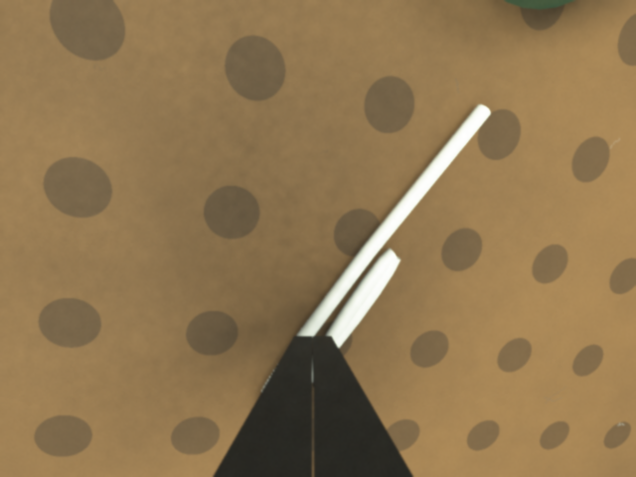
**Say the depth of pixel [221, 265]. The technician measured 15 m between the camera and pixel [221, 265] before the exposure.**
That 15 m doesn't fit this picture. I'd estimate 14.7 centimeters.

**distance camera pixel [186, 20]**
Depth: 12.1 centimeters.

